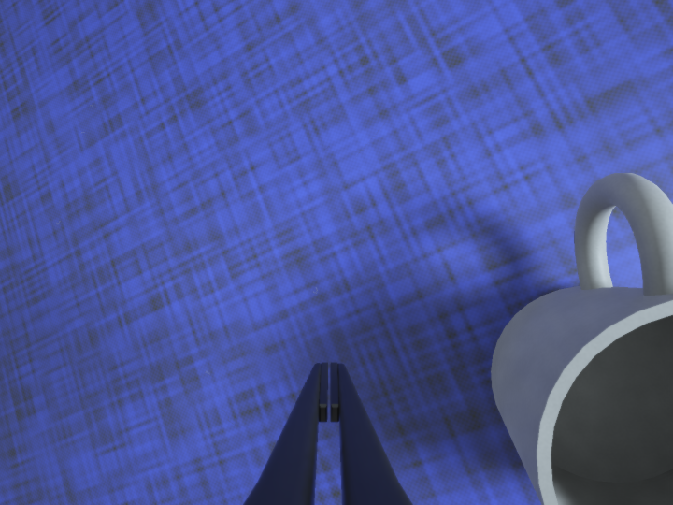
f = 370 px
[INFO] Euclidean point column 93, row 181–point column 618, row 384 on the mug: 297 mm
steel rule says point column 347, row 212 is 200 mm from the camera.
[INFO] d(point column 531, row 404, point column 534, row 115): 138 mm
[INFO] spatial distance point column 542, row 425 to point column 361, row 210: 129 mm
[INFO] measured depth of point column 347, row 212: 200 mm
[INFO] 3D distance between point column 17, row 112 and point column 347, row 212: 263 mm
